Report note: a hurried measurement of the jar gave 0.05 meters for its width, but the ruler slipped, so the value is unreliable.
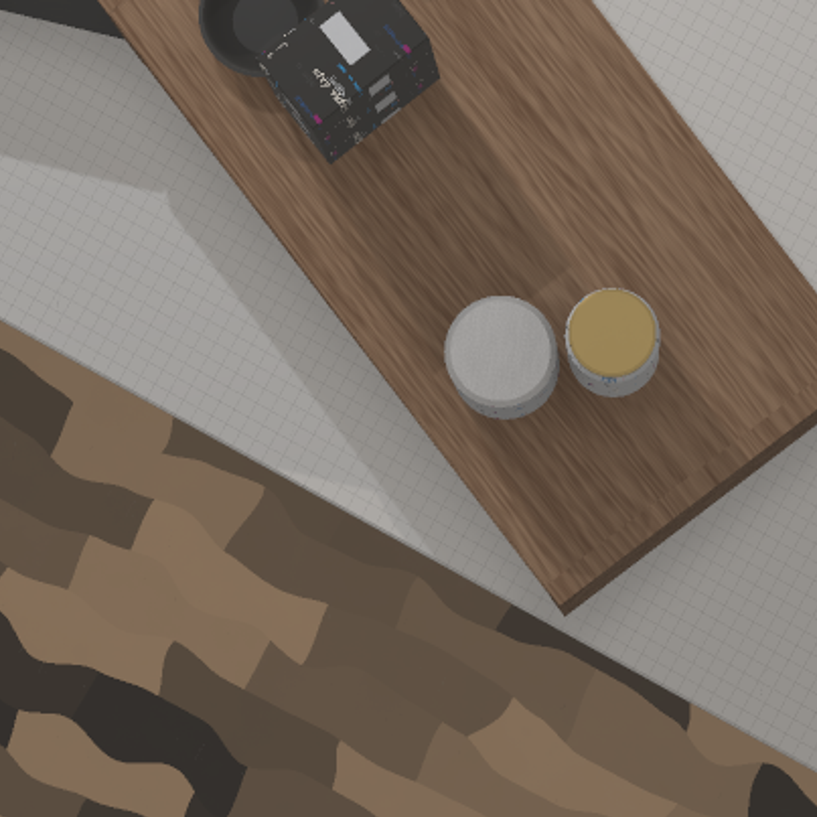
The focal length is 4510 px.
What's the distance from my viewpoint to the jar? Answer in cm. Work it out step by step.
True span ≈ 5.9 cm
Endpoints: (566, 342), (657, 342)
Span in pixels = 657 - 566 = 91 px
Depth = focal length * true span / span in pixels = 4510 * 5.9 / 91 = 292.4 cm
